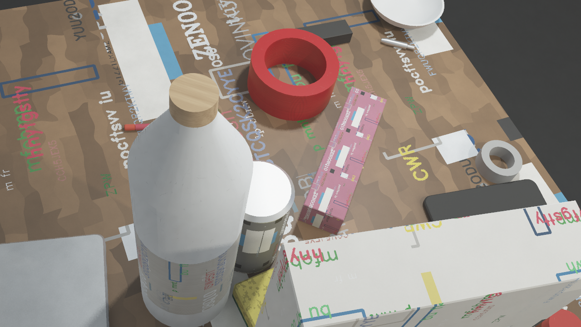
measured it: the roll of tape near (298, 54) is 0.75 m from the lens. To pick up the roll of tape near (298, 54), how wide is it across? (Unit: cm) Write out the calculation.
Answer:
Depth = 75.0 cm (your figure)
Opposite edges: (249, 65), (334, 84)
Size in pixels = √((334 - 249)² + (84 - 65)²) = 87 px
Focal length ≈ 630 px
Real size = depth × size in pixels / focal length = 75.0 × 87 / 630 = 10.4 cm
